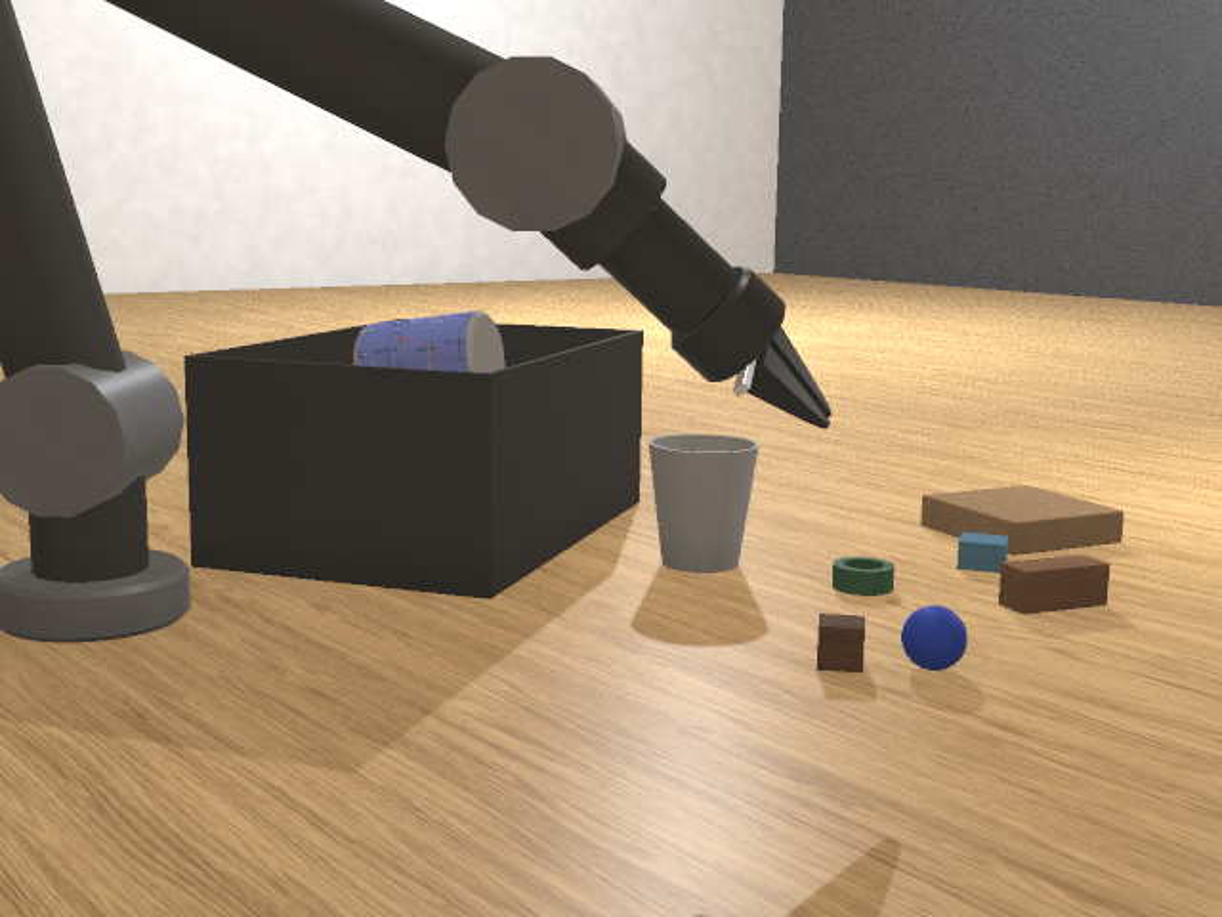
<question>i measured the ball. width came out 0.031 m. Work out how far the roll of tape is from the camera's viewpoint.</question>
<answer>0.863 m from the camera.</answer>
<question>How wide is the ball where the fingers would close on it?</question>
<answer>0.031 m</answer>
